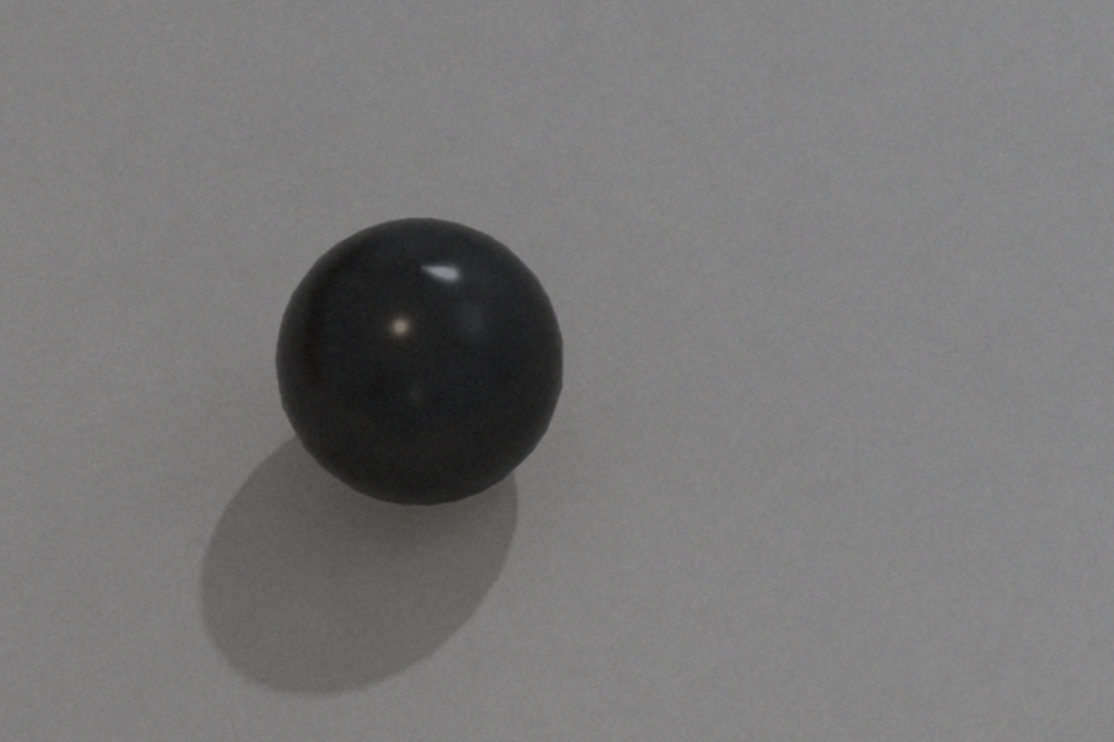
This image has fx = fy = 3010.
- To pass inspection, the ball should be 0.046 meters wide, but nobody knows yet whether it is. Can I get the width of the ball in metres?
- 0.039 meters.
